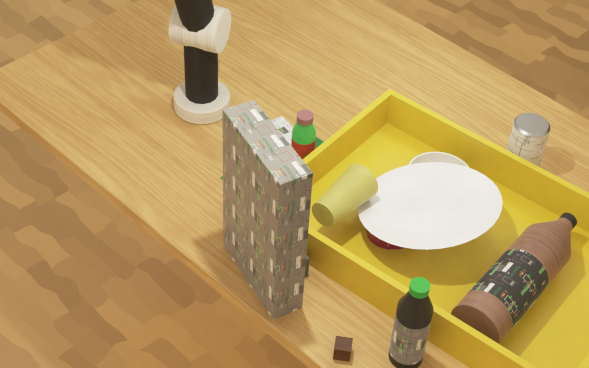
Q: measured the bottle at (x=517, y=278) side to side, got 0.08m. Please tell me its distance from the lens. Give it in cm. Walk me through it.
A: Physical span ≈ 8.0 cm, as given
Edge pixels: (501, 255), (543, 290)
Apparent span = √((543 − 501)² + (290 − 255)²) = 55 px
Focal length ≈ 1020 px
Depth = focal length × physical span ÷ apparent span = 1020 × 8.0 ÷ 55 = 148.4 cm
